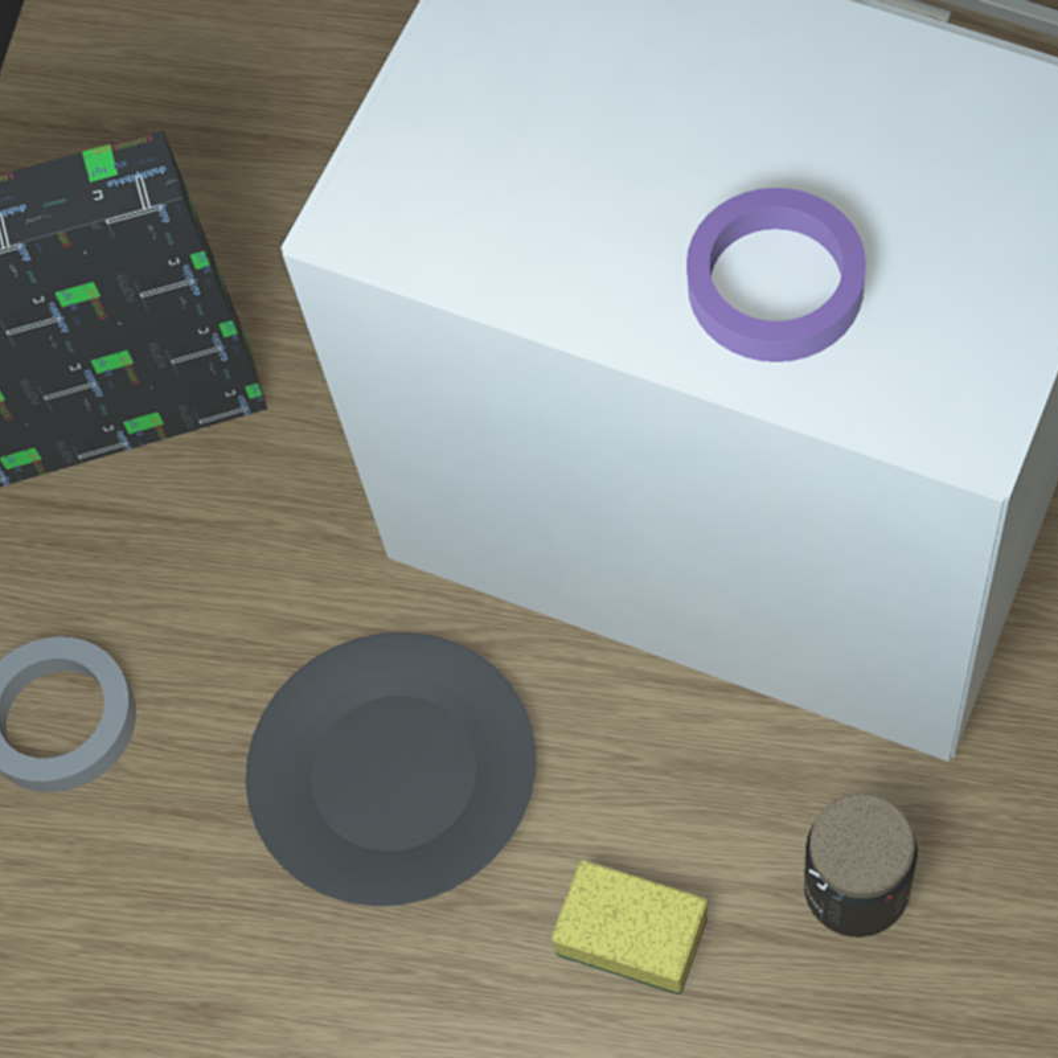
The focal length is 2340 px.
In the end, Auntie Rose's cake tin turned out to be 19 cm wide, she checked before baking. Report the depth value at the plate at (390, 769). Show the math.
Real size ≈ 20.3 cm
Edges: (246, 769), (534, 769)
Size in the image = 534 − 246 = 288 px
Distance = focal length × real size / size in the image = 2340 × 20.3 / 288 = 164.9 cm
